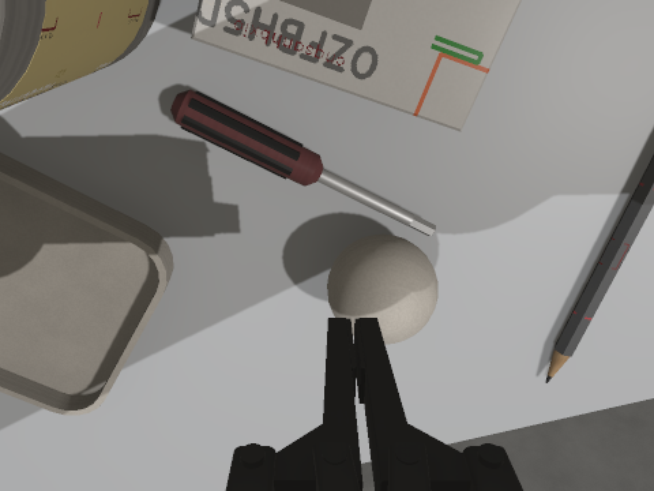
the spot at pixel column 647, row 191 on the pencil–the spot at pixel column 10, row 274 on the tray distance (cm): 24
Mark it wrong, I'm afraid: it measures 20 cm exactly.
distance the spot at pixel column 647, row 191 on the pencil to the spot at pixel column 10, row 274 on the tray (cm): 20
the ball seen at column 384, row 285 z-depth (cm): 14
